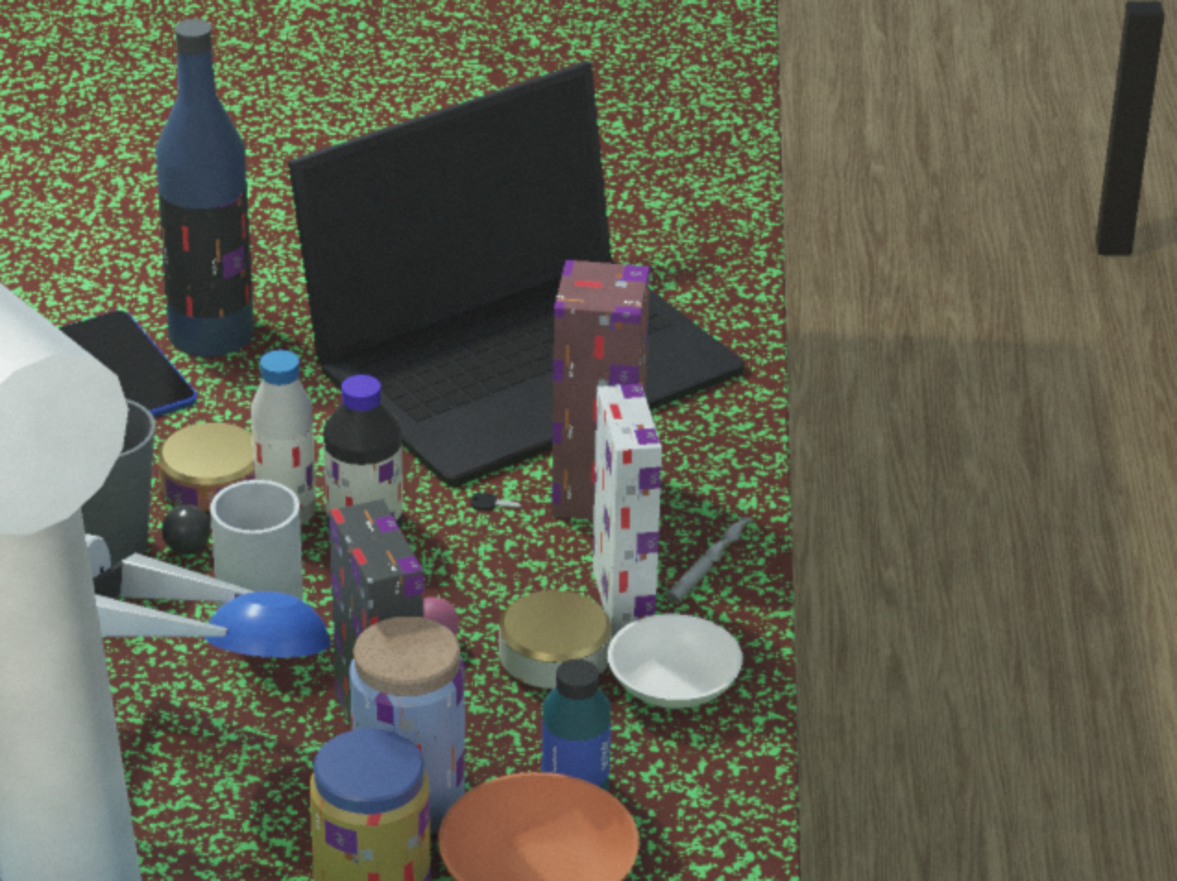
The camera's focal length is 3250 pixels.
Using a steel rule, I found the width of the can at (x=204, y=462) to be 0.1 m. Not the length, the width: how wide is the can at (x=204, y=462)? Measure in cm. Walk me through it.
True size = 10.0 cm (as stated)
No estimate is needed, so the answer is 10.0 cm.
